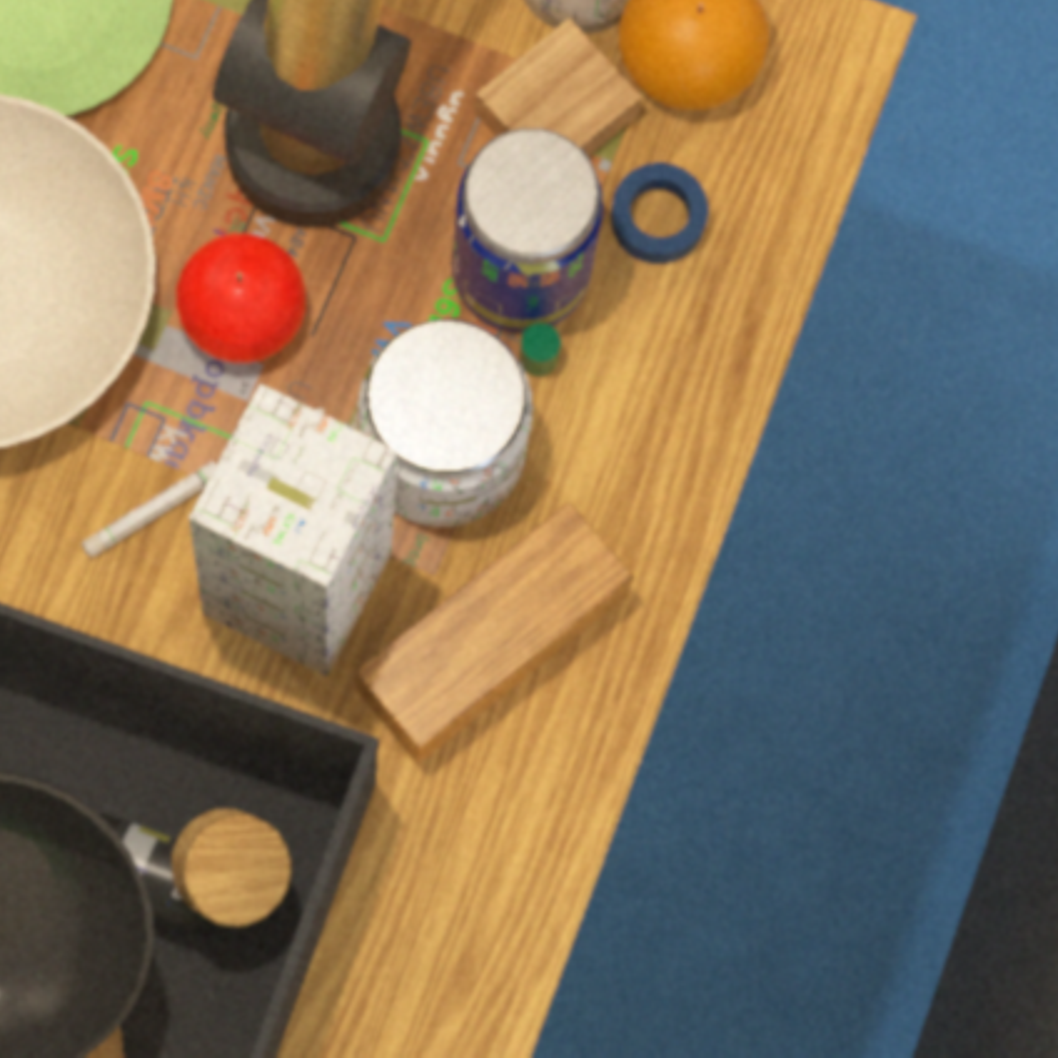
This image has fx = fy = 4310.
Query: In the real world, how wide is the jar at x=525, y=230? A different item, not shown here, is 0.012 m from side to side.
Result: approximately 0.07 m
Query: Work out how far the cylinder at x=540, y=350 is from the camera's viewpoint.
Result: approximately 2.23 m
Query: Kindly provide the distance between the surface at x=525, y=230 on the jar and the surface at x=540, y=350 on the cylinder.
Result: approximately 0.11 m
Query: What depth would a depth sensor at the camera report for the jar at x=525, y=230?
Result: approximately 2.14 m
